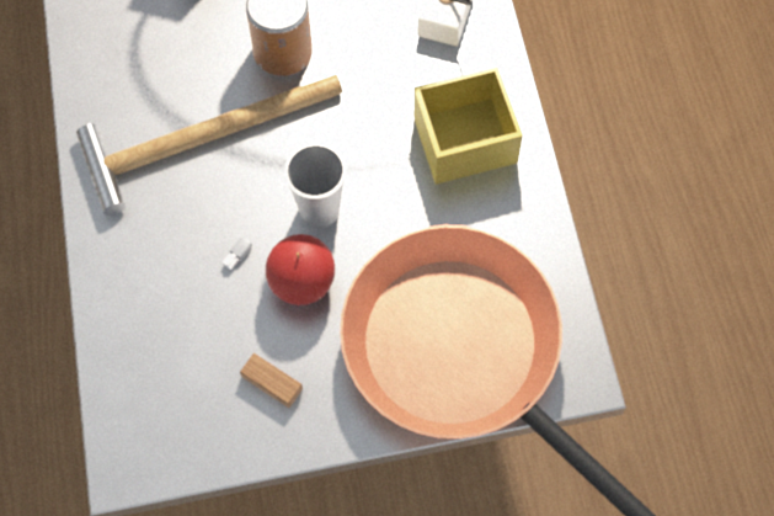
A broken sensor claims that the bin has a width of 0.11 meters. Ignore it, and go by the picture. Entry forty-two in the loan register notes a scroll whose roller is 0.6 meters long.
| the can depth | 1.62 meters. |
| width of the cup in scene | 0.06 meters. |
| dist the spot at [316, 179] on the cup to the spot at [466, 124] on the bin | 0.2 meters. |
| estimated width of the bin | 0.12 meters. |
